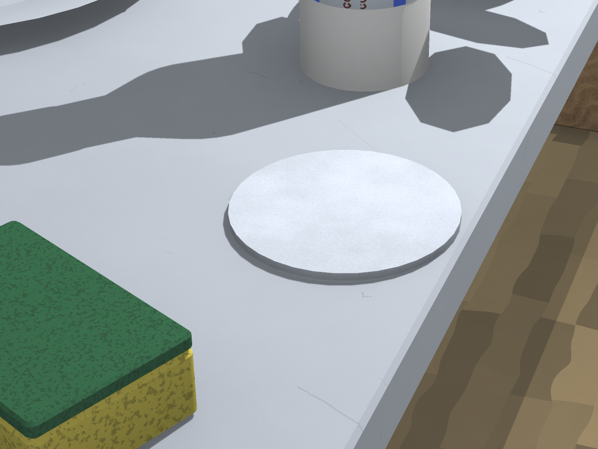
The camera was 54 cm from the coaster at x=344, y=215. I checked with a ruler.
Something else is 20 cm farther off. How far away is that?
74 cm

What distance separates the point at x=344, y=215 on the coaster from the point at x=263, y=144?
7.2 cm

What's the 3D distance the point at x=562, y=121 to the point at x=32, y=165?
155.7 cm

